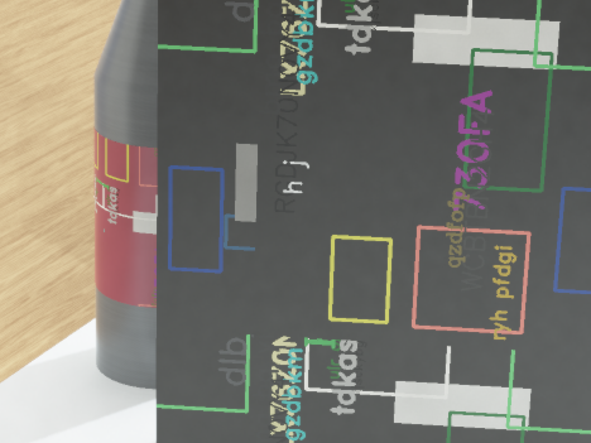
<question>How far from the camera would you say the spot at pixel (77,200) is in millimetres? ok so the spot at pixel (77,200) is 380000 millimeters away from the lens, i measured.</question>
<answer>About 3174 millimeters, going by the photo. Is 380000 millimeters a typo?</answer>
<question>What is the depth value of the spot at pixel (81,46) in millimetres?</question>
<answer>3907 millimeters</answer>
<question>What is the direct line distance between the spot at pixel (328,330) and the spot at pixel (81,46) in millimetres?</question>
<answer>3121 millimeters</answer>
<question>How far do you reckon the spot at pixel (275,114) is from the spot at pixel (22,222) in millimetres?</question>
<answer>2311 millimeters</answer>
